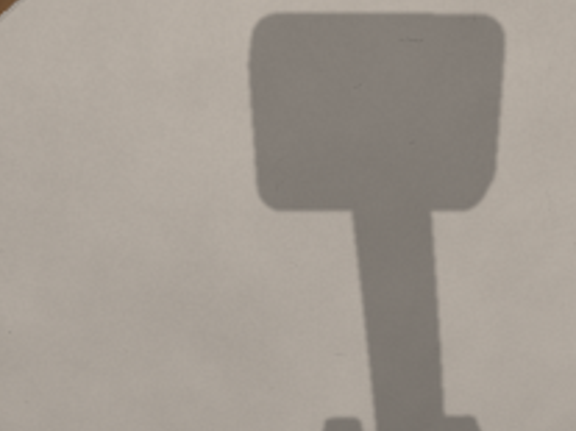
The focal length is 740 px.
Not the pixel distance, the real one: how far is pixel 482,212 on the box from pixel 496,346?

about 0.033 m

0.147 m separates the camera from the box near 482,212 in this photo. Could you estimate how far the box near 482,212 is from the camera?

0.147 m

